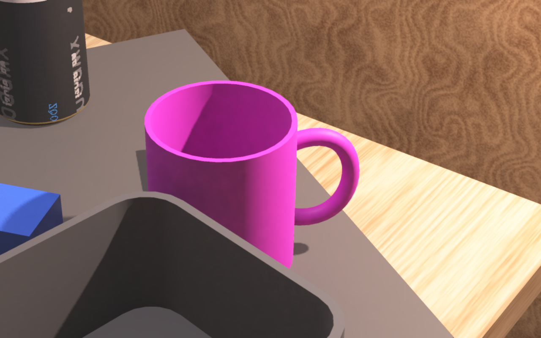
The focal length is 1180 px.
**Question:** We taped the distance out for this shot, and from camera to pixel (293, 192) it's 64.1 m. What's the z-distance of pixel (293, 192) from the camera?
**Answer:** Roughly 64.1 cm. The 64.1 m figure must have the wrong number or unit.

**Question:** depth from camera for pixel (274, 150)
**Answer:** approximately 60.2 cm

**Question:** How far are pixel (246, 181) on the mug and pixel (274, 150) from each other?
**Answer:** approximately 2.1 cm

